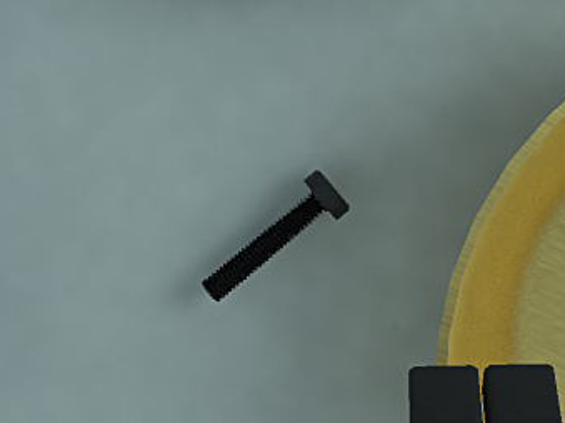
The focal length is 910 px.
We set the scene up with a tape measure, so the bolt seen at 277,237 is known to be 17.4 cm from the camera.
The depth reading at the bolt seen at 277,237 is 17.4 cm.
